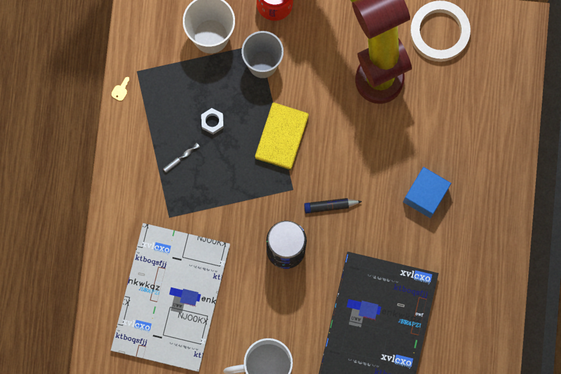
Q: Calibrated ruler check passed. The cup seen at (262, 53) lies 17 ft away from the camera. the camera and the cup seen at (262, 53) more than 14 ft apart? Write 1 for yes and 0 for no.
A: 1
